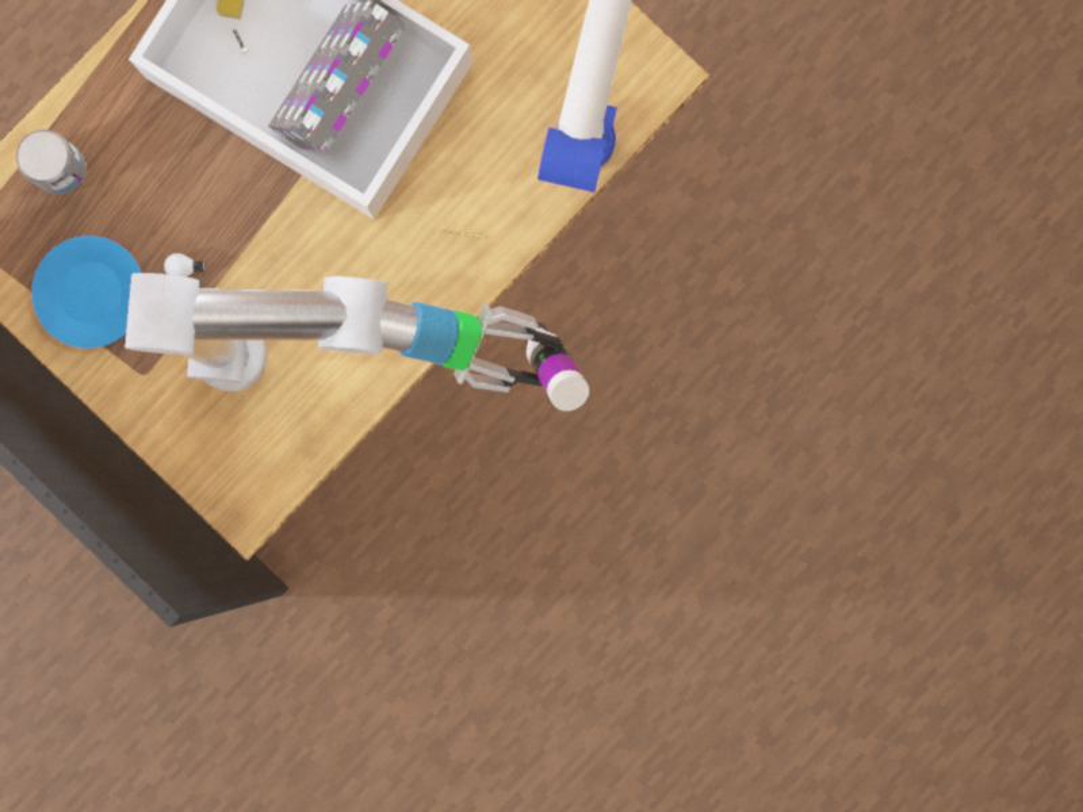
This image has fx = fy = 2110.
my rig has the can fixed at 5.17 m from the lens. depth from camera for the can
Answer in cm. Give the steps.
Distance from the camera ≈ 517.0 cm (from the question)
So the depth is 517.0 cm.
